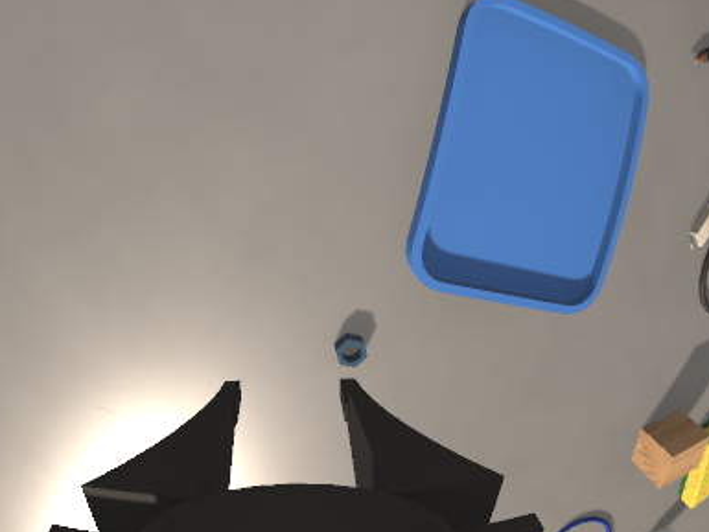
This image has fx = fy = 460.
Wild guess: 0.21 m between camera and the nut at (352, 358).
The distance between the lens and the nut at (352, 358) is 0.254 m.
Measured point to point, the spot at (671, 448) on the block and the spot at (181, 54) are 0.444 m apart.
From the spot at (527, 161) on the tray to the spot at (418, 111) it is 0.069 m.
